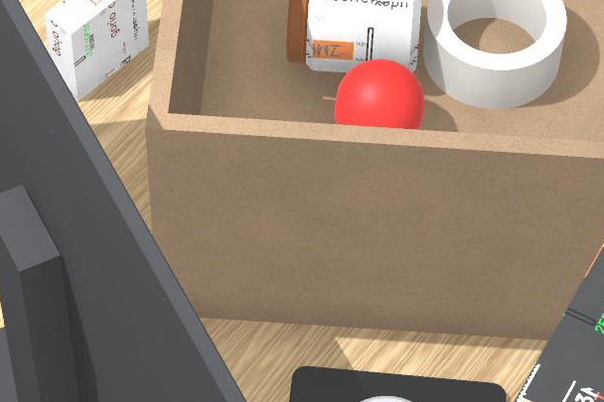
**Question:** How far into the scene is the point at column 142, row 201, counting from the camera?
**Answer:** 62.3 in

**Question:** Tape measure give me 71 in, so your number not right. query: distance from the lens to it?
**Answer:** 71 in

